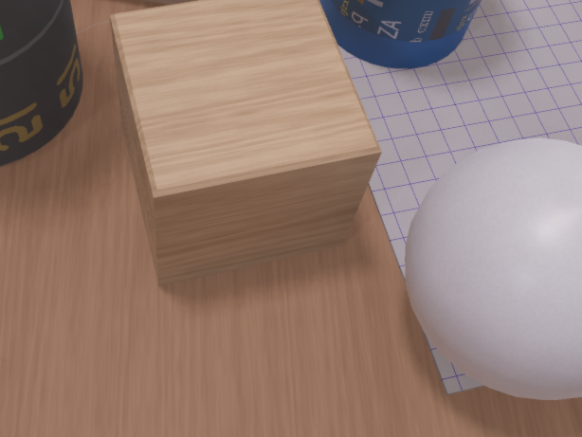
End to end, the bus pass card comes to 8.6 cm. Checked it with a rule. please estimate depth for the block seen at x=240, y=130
Roughly 19.3 cm.
